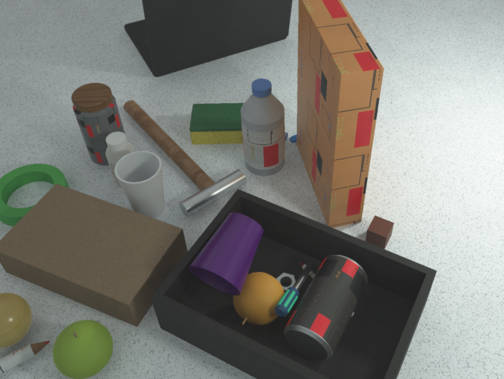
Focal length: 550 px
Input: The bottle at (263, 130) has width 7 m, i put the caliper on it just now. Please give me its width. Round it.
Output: Roughly 7 cm. The 7 m figure must have the wrong number or unit.
